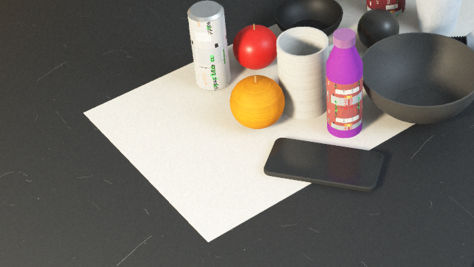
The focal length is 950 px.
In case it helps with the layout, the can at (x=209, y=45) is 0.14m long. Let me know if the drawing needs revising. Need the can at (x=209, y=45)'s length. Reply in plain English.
The span of the can at (x=209, y=45) along its longest direction is 0.14m.
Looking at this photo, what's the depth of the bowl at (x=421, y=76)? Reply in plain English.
The bowl at (x=421, y=76) sits 1.45m from the camera.
